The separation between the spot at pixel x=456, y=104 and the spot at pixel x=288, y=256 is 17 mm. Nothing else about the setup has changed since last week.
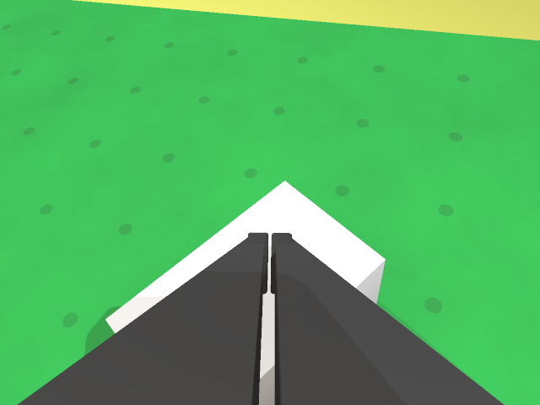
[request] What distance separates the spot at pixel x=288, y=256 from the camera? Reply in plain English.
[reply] 11.3 centimetres.
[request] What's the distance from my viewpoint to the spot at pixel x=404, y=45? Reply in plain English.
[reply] 27.3 centimetres or so.
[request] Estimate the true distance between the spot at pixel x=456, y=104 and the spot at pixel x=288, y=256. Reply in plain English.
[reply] That 17 mm doesn't fit this picture. I'd estimate 17.1 centimetres.
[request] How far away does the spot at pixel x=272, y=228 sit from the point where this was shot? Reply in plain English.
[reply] Estimated at 16.1 centimetres.
